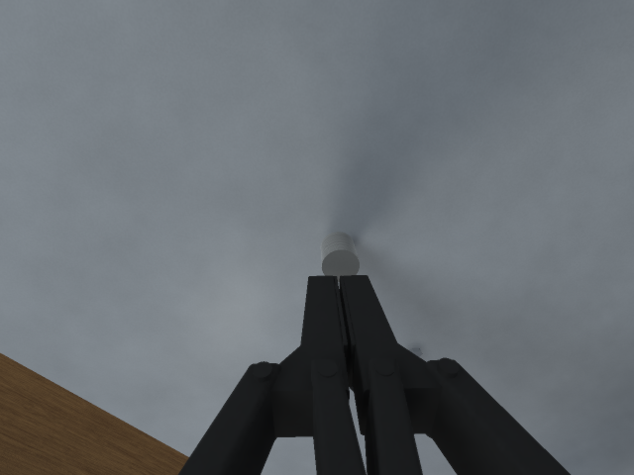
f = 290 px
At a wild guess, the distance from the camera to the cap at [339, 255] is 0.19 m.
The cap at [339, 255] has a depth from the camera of 0.118 m.
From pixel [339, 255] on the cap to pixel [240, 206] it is 0.048 m.
